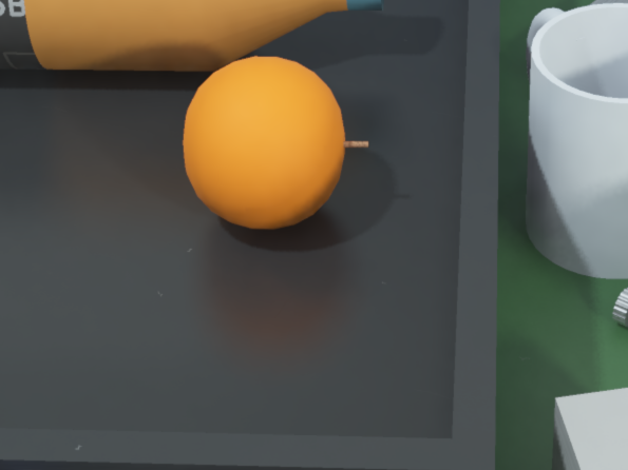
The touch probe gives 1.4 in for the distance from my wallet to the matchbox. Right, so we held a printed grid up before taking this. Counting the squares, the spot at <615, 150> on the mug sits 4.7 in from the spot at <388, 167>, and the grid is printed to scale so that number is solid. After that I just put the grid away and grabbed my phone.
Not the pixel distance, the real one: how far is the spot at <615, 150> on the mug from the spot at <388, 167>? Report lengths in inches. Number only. 4.7
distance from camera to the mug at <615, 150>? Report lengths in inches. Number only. 23.1
